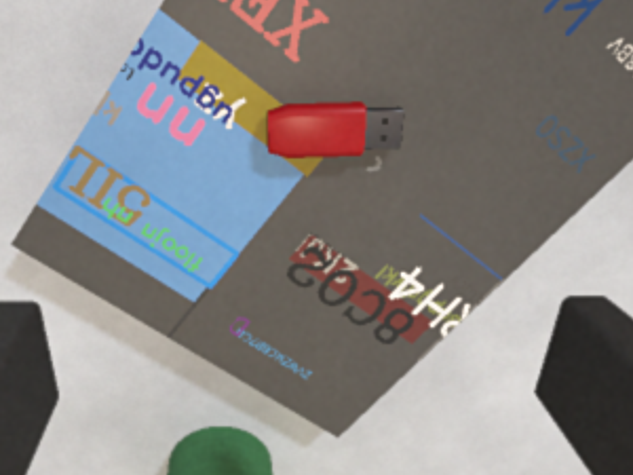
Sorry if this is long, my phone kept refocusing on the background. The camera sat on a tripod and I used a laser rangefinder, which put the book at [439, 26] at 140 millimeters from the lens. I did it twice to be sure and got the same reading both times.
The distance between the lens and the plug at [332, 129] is 139 millimeters.
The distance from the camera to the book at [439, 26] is 140 millimeters.
